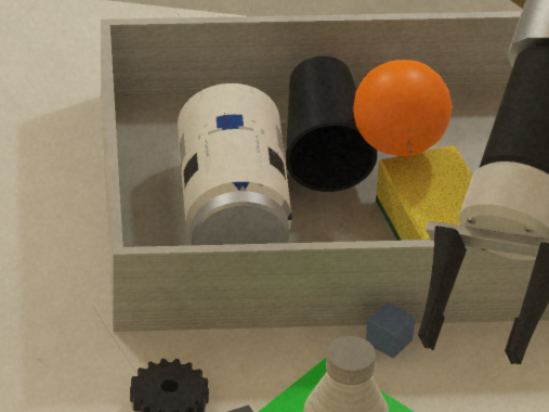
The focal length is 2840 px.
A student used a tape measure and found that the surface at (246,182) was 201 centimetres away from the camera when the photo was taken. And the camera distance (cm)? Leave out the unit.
201
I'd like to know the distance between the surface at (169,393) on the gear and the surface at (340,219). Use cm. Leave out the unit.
23
